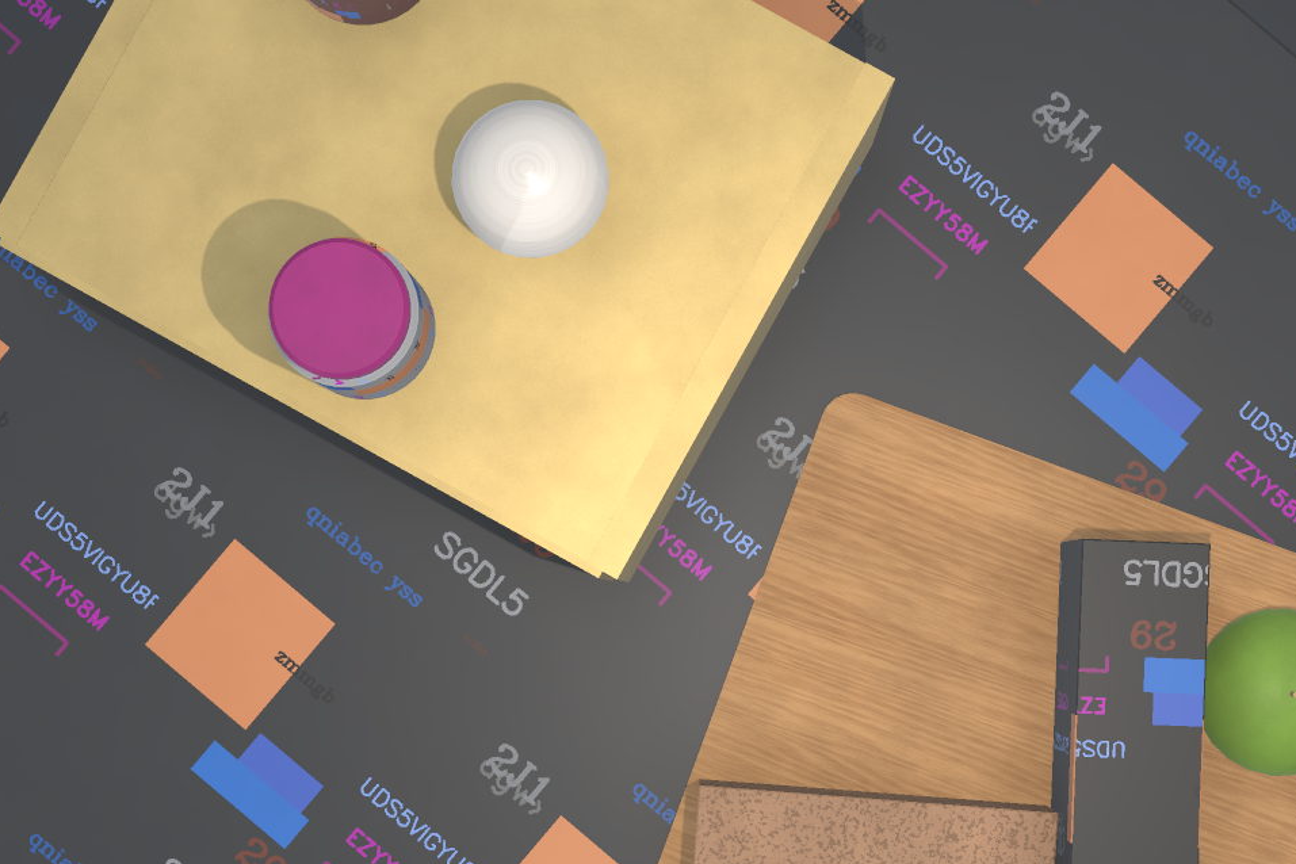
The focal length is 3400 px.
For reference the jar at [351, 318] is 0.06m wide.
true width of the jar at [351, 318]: 0.06m.
